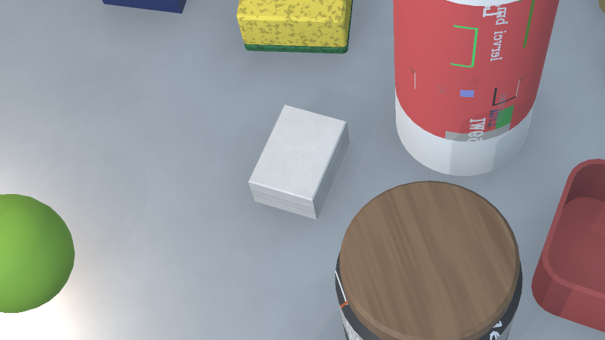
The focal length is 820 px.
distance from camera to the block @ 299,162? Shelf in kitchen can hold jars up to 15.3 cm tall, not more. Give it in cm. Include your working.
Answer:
Physical size: about 4.7 cm
Opposite edges: (265, 146), (335, 175)
Size in pixels = sqrt((335 - 265)^2 + (175 - 146)^2) = 76 px
Distance from the camera = focal length * physical size / size in pixels = 820 * 4.7 / 76 = 50.7 cm
